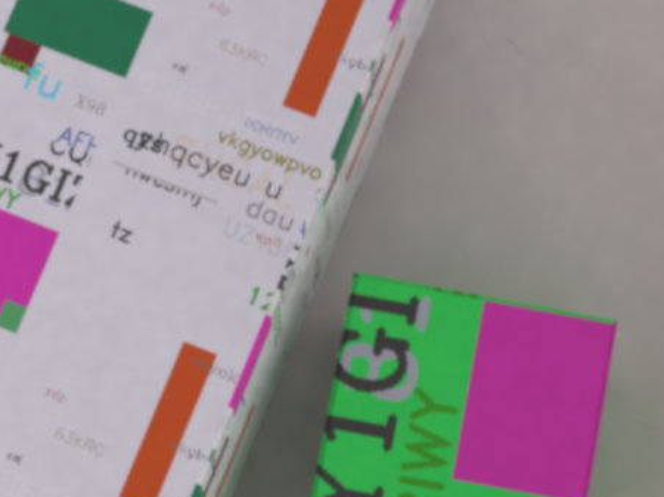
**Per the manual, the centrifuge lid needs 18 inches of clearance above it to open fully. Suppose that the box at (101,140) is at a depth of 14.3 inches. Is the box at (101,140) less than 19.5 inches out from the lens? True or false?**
true

